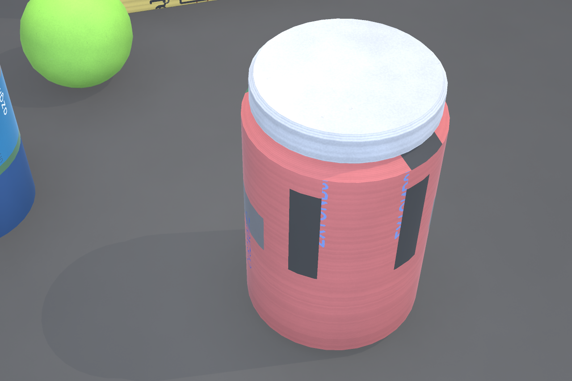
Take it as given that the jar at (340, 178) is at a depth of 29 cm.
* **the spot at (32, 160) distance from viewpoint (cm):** 45
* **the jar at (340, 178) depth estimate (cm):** 29
